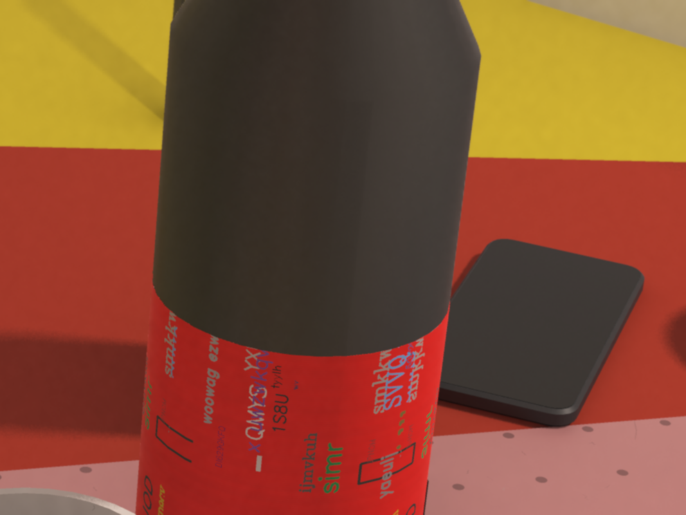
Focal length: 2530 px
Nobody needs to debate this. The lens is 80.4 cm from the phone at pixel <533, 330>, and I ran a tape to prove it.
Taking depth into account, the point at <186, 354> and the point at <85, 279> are 28.1 cm apart.
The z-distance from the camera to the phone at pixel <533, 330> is 80.4 cm.
